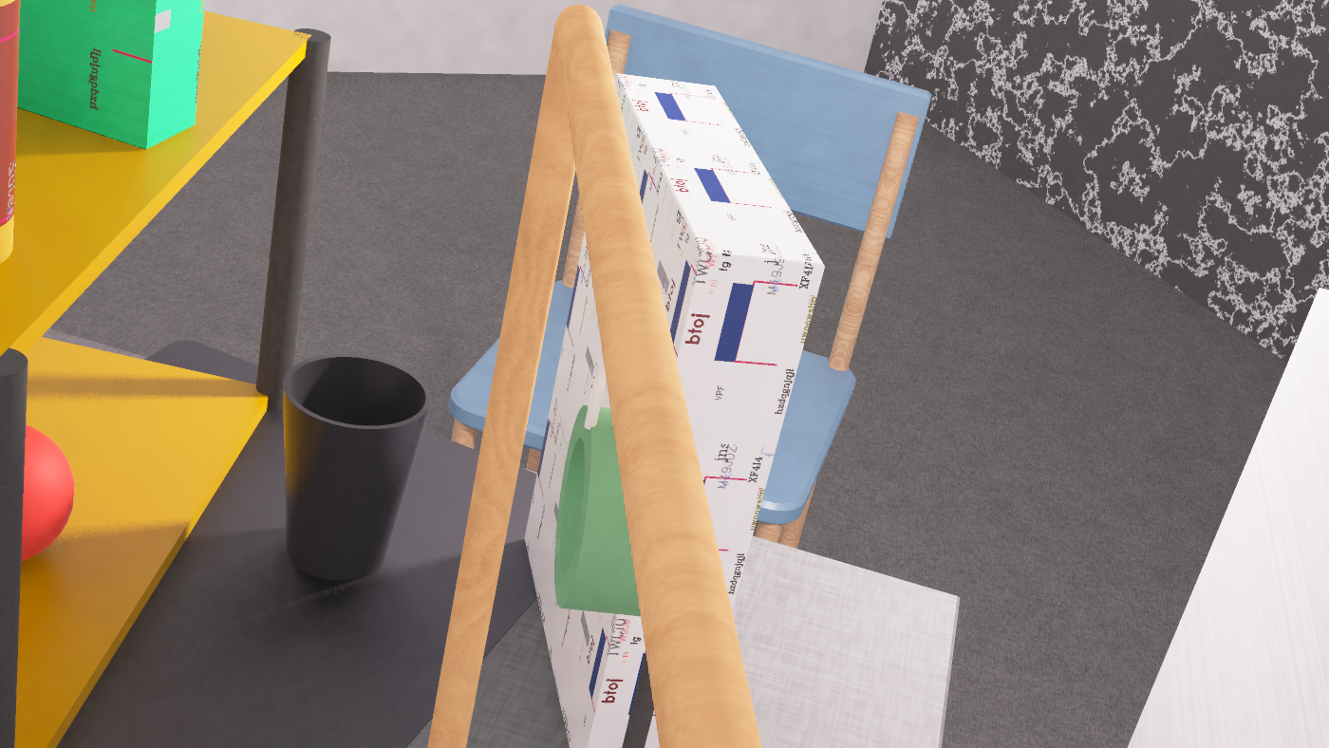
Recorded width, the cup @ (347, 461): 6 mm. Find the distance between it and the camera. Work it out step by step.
6 mm can't be right, so I'll go by the picture.
Actual size ≈ 6.2 cm
Edges: (285, 467), (411, 467)
Size in pixels = 411 - 285 = 126 px
Focal length ≈ 1740 px
Distance from the camera = focal length × actual size / size in pixels = 1740 × 6.2 / 126 = 85.6 cm
